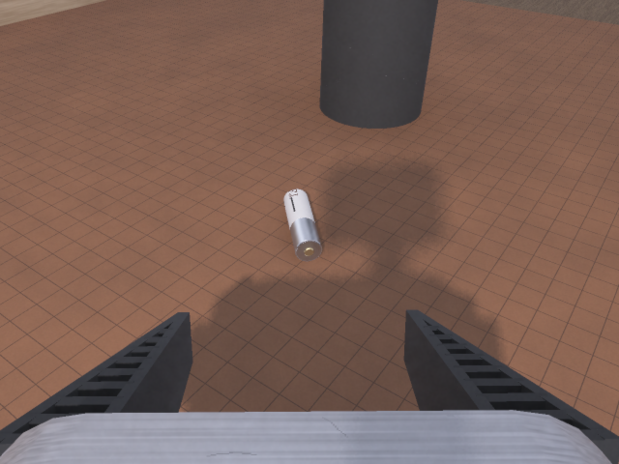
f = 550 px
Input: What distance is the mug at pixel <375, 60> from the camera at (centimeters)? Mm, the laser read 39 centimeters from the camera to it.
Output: 39
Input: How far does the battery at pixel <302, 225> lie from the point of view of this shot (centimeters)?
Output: 29.1
